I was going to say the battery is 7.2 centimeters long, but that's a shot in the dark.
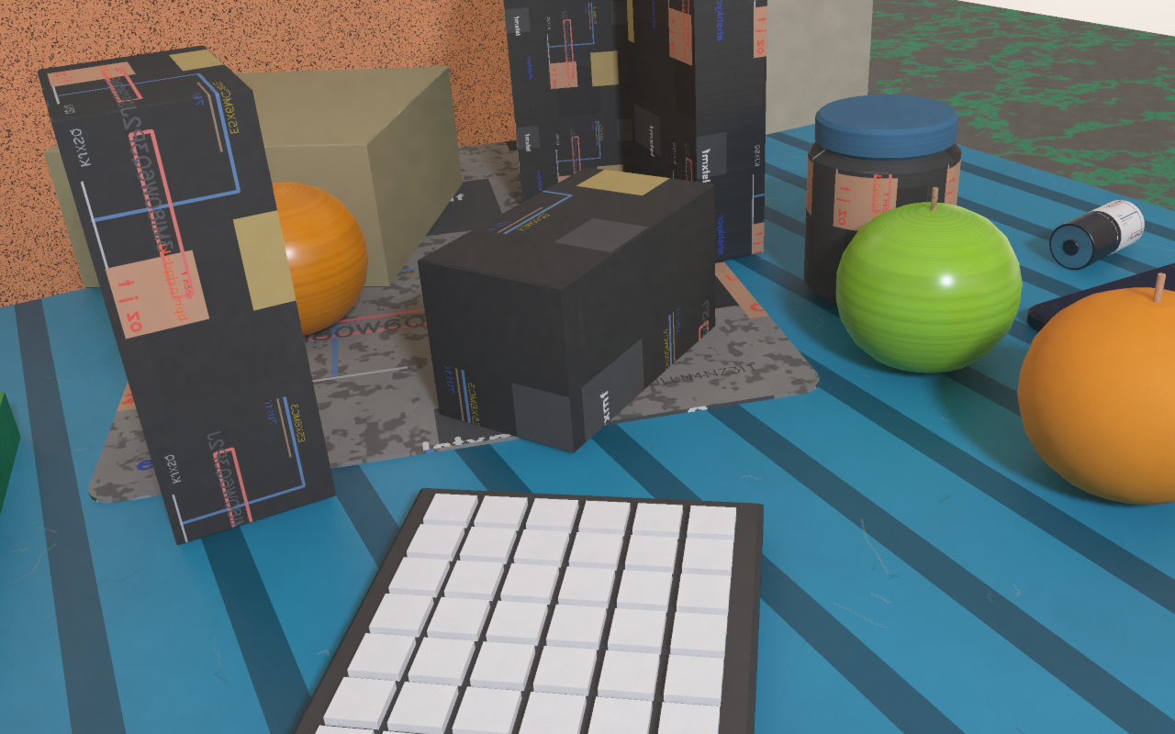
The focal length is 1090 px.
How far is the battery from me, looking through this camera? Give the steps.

Physical size ≈ 5.5 cm
Edges: (1053, 255), (1140, 212)
Apparent size = √((1140 − 1053)² + (255 − 212)²) = 97 px
Depth = focal length × physical size / apparent size = 1090 × 5.5 / 97 = 61.8 cm
